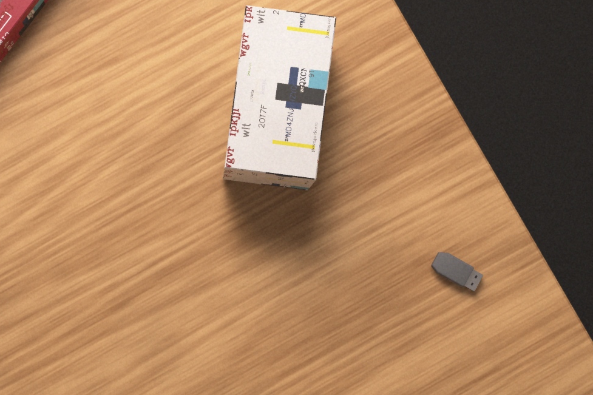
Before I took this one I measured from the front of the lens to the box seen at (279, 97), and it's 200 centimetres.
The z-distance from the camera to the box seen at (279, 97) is 200 centimetres.
